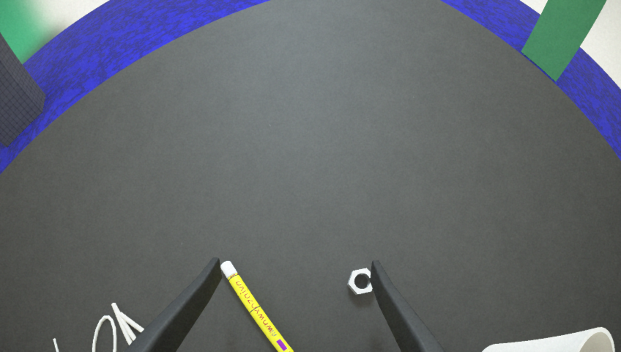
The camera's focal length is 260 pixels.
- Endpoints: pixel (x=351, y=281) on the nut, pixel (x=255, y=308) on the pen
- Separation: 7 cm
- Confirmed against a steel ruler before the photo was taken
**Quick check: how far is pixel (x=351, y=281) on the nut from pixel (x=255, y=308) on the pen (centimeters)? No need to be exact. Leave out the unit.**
7

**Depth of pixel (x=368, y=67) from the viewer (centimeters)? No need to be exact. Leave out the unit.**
29

